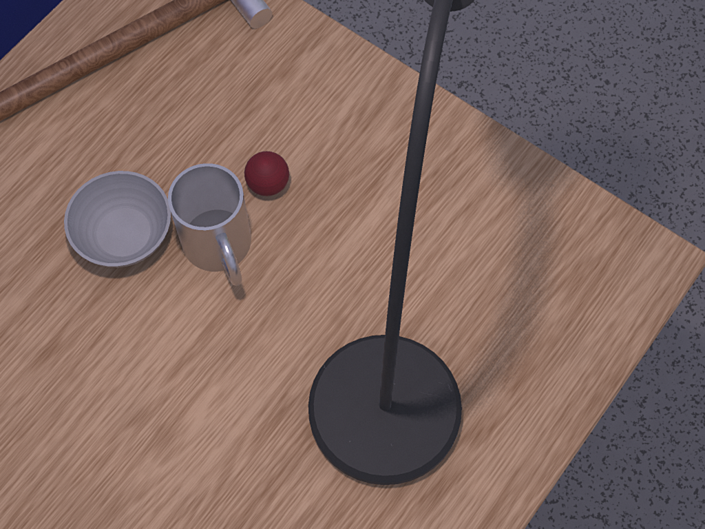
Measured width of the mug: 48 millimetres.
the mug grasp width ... 48 millimetres
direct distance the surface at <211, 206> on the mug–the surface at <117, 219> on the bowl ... 68 millimetres
